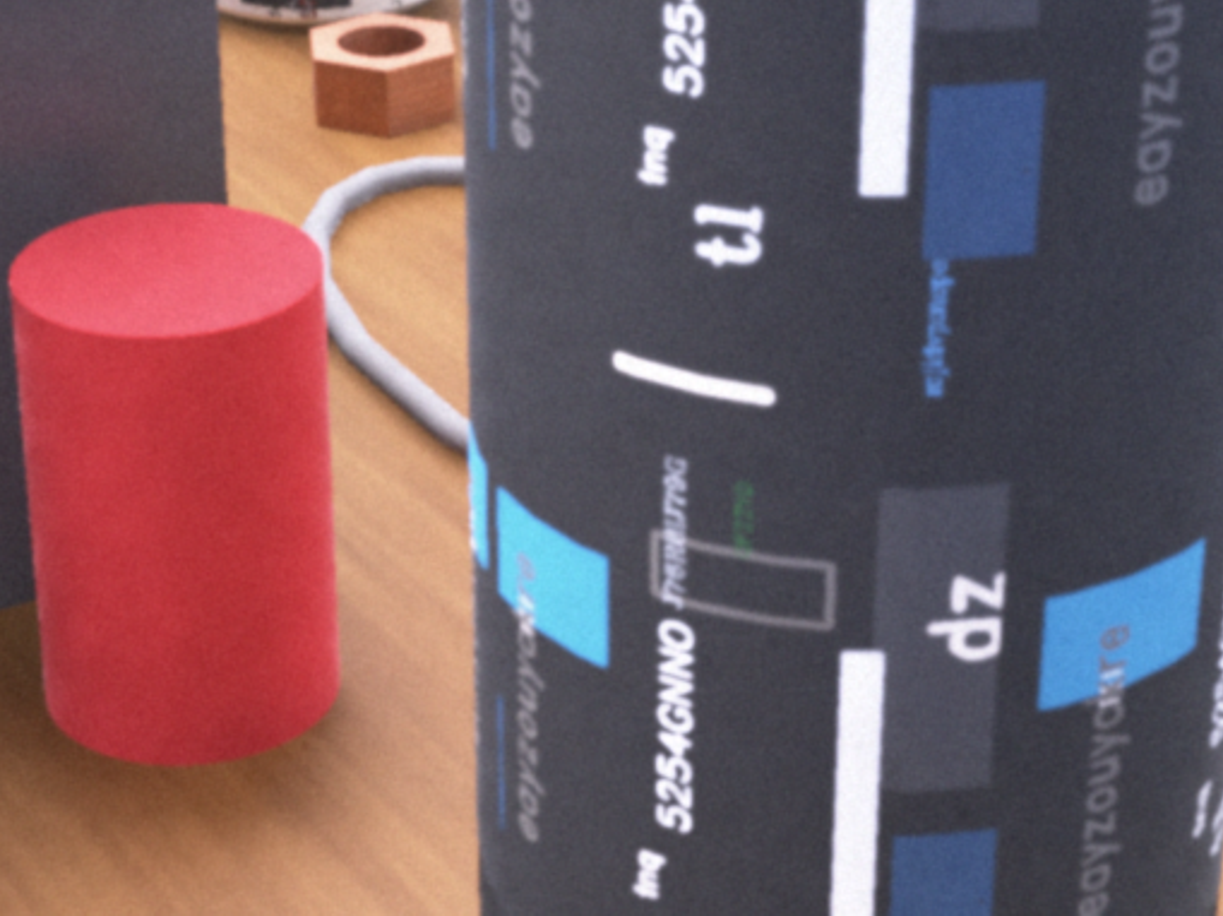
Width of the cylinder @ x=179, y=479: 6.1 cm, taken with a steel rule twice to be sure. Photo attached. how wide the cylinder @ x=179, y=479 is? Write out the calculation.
Real size ≈ 6.1 cm, as given
There's nothing to calculate: the width is 6.1 cm.
